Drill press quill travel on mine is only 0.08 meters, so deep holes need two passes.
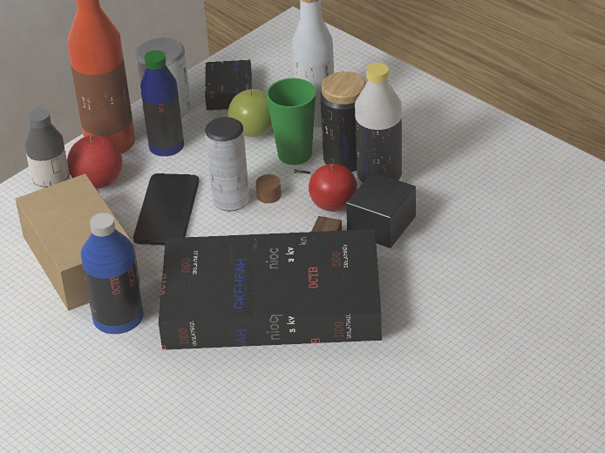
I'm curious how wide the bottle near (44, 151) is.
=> Roughly 0.05 meters.
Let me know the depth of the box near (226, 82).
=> Roughly 2.4 meters.
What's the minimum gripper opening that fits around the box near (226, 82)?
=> Roughly 0.07 meters.
